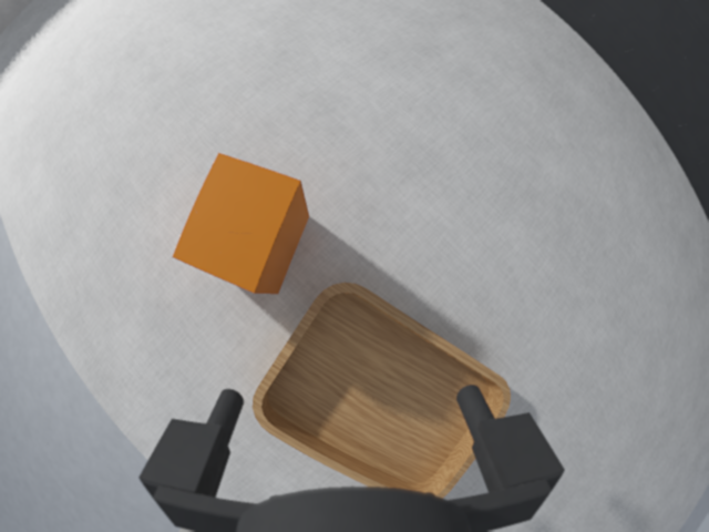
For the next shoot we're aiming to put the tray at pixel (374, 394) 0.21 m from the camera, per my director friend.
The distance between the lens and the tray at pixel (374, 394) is 0.266 m.
